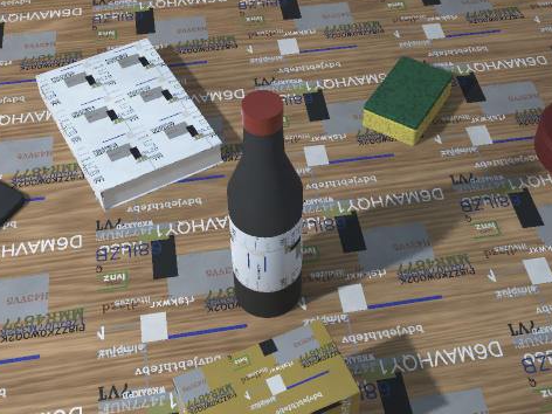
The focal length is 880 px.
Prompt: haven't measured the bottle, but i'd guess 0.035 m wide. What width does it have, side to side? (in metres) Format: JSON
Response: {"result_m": 0.057}

